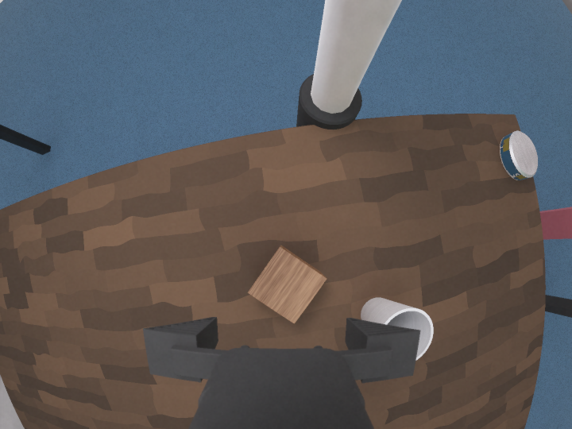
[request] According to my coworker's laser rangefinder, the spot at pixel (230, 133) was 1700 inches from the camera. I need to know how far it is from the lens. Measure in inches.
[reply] Roughly 46.9 inches. The 1700 inches figure must have the wrong number or unit.
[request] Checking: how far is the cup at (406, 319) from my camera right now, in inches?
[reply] 11.5 inches
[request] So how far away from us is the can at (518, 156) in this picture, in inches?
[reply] 12.7 inches
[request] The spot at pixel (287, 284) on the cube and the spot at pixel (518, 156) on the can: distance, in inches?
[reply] 16.8 inches
